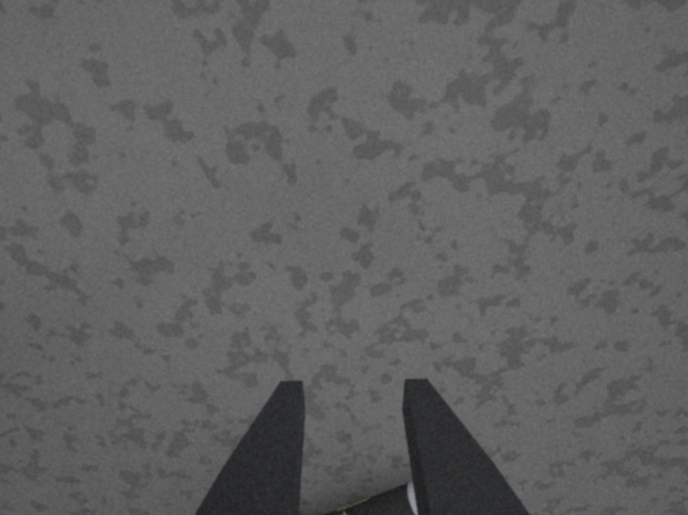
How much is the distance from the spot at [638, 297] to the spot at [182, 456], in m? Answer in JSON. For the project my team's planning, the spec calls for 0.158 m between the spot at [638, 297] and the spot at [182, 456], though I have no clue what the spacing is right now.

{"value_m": 0.204}

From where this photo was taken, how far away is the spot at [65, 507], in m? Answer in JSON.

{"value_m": 0.225}

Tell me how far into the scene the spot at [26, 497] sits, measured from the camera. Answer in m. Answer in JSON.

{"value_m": 0.22}

